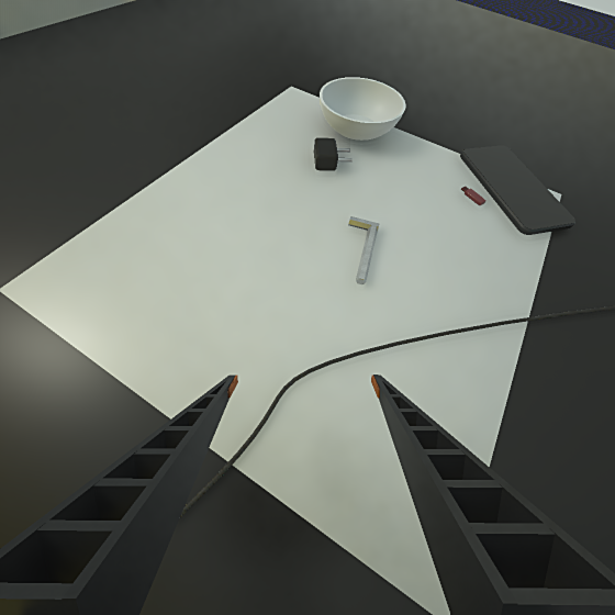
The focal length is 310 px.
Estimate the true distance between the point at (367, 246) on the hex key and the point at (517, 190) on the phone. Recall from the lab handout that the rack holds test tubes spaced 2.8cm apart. Roughly 21.7cm in a straight line.
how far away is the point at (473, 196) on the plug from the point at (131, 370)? Estimated: 39.5cm.
